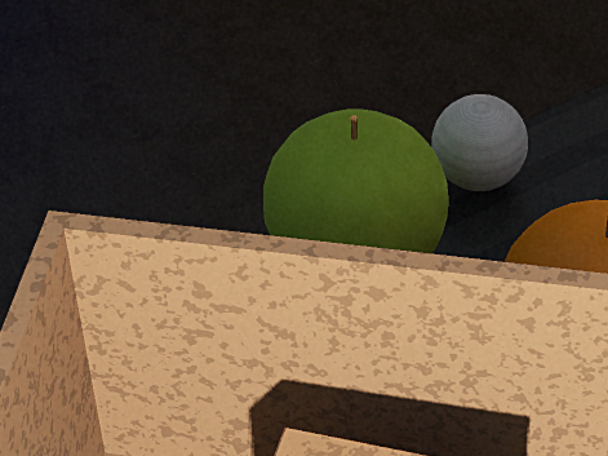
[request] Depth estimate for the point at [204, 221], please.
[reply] Roughly 186 cm
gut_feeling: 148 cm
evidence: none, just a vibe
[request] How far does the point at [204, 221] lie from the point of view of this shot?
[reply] Roughly 186 cm
